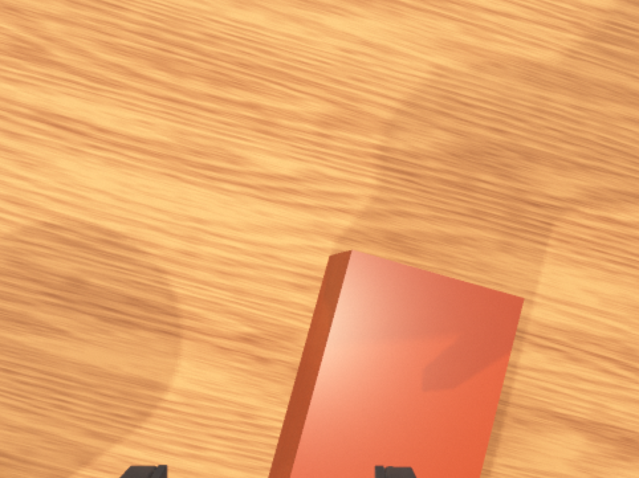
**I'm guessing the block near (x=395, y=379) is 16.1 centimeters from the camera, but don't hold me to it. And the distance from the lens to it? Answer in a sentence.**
Its depth is about 18 centimeters.

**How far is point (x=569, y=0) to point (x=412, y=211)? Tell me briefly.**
About 12.2 centimeters apart.

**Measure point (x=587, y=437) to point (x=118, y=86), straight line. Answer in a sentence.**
It comes to 25.4 centimeters.

